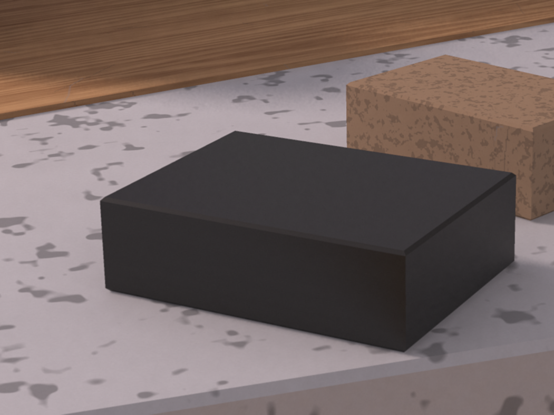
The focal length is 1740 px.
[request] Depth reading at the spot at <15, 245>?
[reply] 424 millimeters.
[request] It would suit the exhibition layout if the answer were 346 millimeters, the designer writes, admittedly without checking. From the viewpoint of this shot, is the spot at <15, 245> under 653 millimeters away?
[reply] Yes.
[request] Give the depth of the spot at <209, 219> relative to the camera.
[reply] 373 millimeters.
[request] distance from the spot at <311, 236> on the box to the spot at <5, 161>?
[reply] 150 millimeters.
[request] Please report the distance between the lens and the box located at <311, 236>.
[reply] 361 millimeters.
